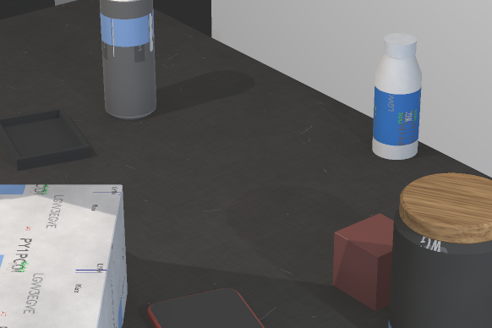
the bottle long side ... 12 cm.
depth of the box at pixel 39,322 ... 90.6 cm.
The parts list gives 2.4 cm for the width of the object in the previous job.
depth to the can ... 137.5 cm.
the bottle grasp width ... 4.2 cm.
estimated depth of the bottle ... 128.9 cm.
